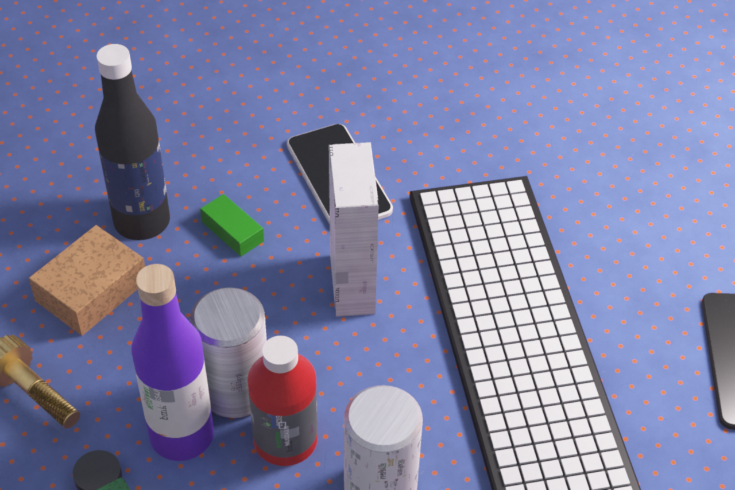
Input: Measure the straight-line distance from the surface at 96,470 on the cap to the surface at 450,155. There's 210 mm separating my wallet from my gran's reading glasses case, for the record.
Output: 531 mm.
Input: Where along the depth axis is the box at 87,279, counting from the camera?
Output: 1324 mm.
